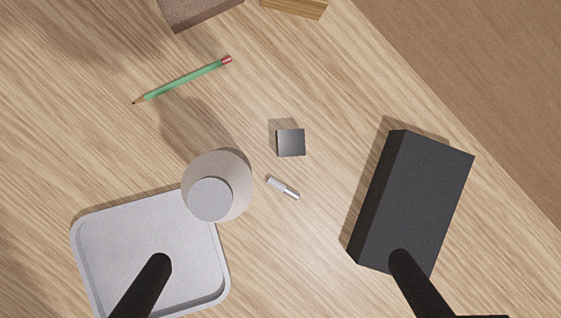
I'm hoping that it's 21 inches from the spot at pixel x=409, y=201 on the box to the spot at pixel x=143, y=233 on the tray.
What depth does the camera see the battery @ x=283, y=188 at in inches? 15.8 inches.
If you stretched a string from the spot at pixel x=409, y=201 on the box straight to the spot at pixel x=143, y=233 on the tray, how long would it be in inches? 12.5 inches.
